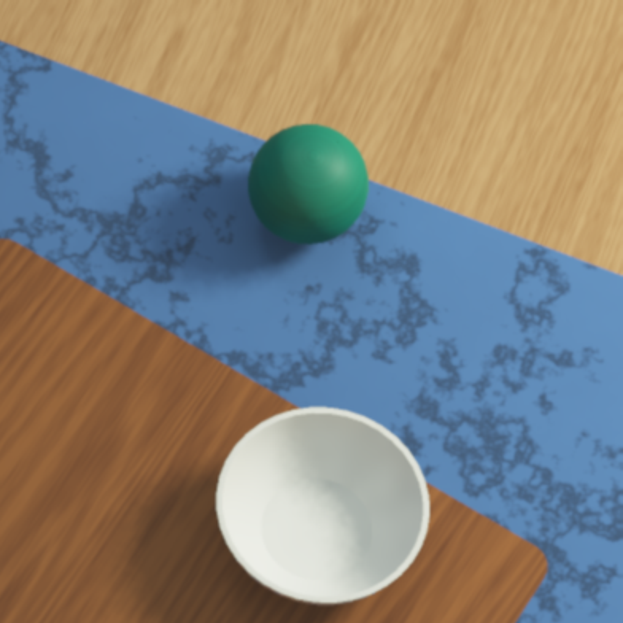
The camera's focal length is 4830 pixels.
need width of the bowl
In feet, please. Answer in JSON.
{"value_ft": 0.4}
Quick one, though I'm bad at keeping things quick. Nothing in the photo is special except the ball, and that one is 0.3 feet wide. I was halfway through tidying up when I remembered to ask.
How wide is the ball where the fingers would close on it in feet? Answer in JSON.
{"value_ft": 0.3}
